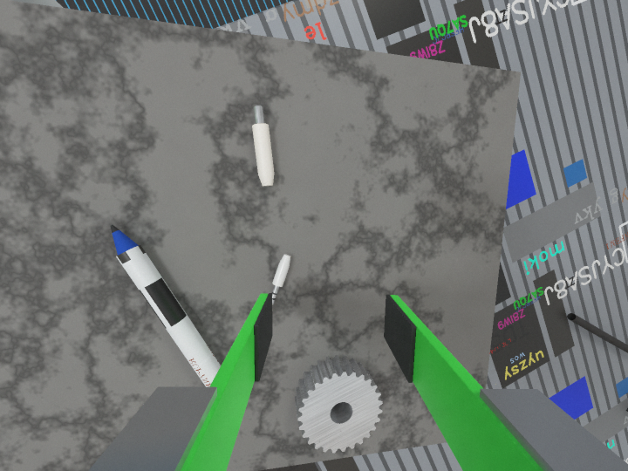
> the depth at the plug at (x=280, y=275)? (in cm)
about 16.7cm
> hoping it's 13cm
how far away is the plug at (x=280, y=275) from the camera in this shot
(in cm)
about 16.7cm
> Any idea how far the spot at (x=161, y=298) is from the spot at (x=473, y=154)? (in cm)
about 22.4cm
